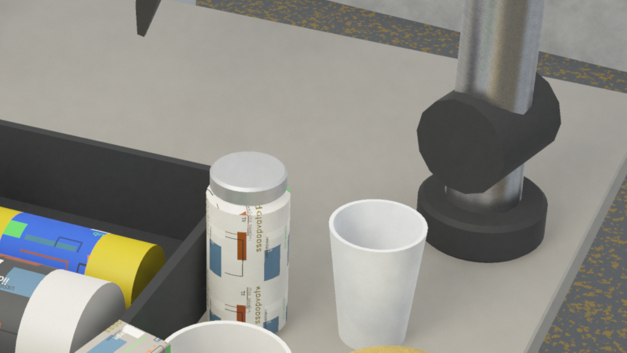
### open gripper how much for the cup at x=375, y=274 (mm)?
62 millimeters

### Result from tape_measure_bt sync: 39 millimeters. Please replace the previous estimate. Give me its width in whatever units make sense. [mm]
39 millimeters

